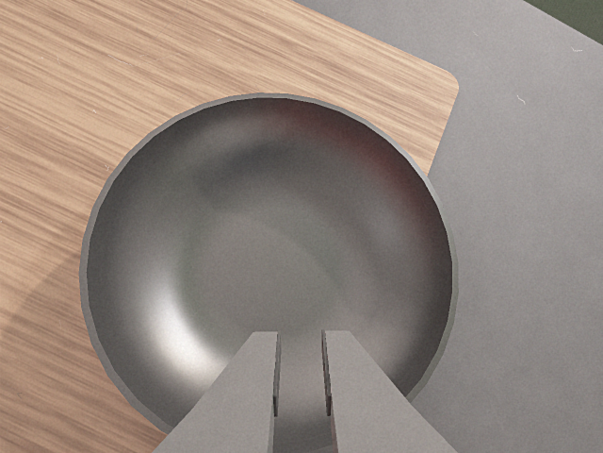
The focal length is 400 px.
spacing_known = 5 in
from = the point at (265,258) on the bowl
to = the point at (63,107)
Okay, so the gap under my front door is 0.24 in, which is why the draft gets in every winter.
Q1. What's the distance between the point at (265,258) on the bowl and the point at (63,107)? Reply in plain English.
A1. I get 5 in.

